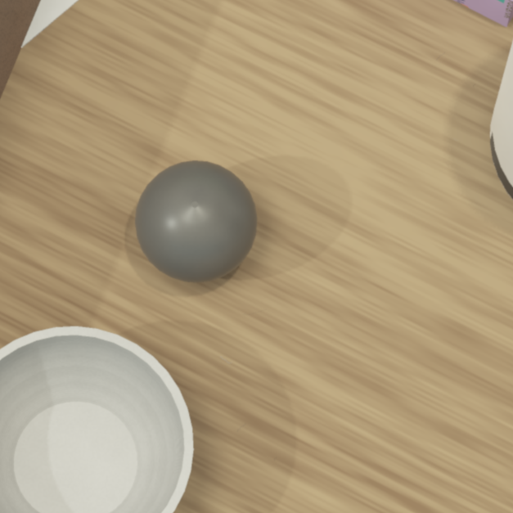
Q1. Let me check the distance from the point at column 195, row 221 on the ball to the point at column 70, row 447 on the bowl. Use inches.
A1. 3.6 in

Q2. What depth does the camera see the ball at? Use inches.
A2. 37.4 in

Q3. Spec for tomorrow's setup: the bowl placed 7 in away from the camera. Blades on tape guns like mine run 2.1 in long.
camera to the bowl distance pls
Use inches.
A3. 38.3 in

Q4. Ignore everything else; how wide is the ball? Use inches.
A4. 1.6 in

